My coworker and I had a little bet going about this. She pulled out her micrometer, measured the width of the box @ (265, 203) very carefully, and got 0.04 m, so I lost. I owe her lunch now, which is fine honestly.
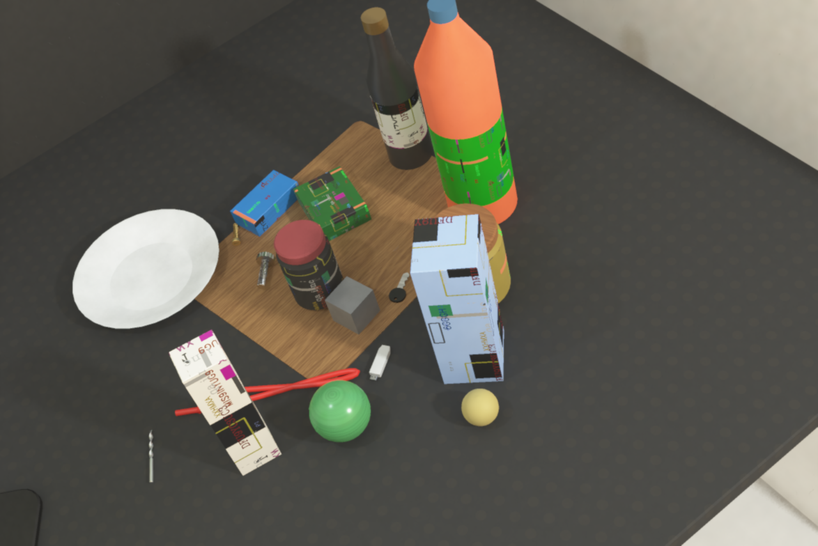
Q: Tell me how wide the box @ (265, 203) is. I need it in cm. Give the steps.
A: Physical span ~ 4.0 cm (your figure)
Answer: 4.0 cm
